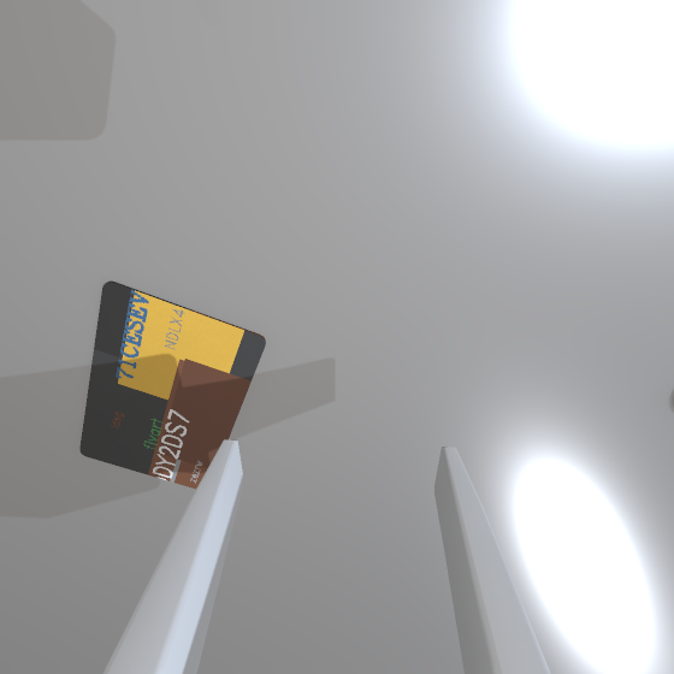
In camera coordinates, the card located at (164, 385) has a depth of 6.5 in.
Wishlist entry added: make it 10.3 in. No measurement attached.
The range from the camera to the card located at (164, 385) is 6.5 in.
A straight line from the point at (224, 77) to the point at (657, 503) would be 8.6 in long.
